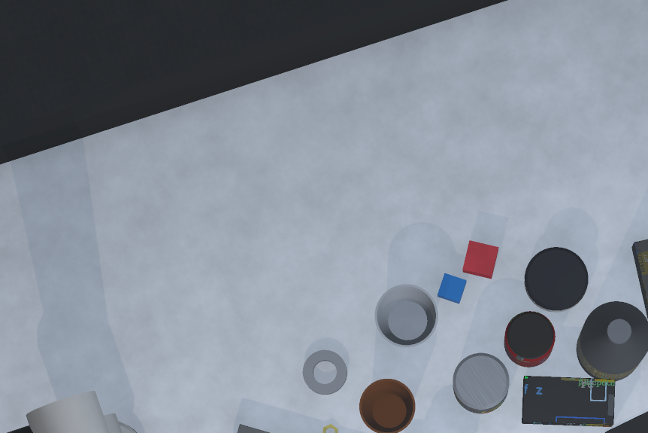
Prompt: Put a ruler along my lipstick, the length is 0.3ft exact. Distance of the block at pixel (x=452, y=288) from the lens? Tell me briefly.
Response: 14.6ft, roughly.

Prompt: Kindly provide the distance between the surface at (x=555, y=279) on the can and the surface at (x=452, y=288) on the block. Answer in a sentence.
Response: I get 0.5ft.

